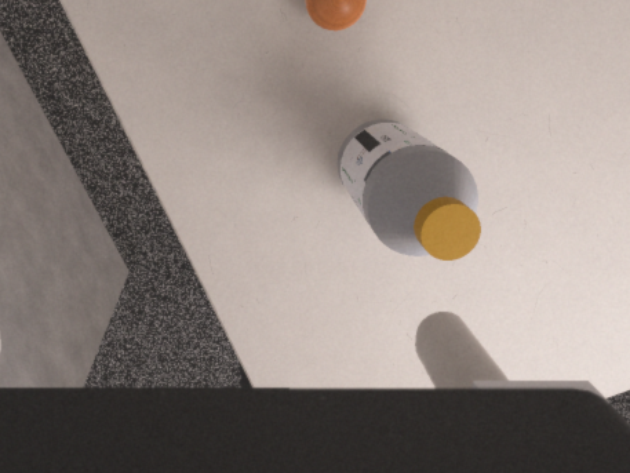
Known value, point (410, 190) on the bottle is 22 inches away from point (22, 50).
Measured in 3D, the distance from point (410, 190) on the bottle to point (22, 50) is 22 inches.
